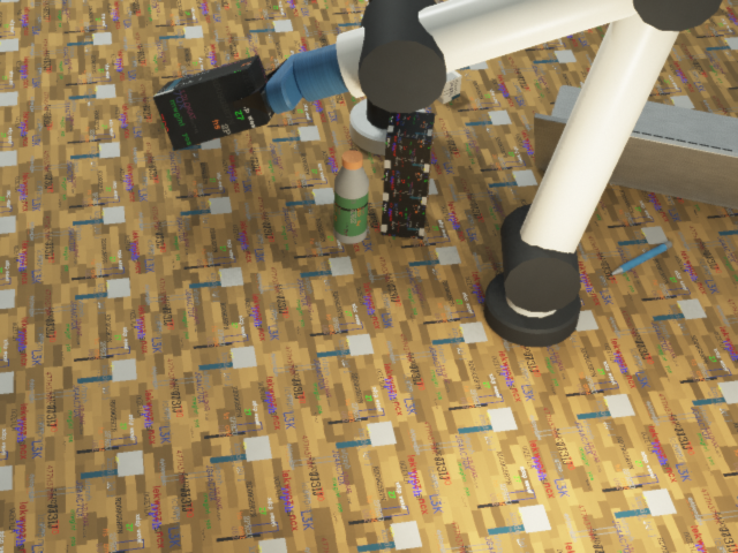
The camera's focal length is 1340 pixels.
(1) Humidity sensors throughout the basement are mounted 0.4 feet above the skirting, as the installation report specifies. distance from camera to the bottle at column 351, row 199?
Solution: 6.4 feet, roughly.
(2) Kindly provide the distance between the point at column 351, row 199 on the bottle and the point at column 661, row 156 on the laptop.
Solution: About 1.5 feet.
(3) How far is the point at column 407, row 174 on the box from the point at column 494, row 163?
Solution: Approximately 0.9 feet.
